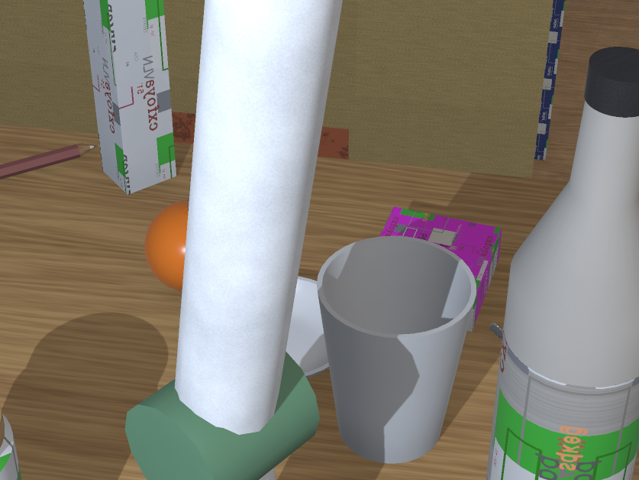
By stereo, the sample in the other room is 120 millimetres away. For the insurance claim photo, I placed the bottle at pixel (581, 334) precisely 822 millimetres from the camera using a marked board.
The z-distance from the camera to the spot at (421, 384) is 1006 millimetres.
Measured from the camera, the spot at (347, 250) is 1047 millimetres away.
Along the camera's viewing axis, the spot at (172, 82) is 2877 millimetres out.
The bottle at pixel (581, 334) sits 822 millimetres from the camera.
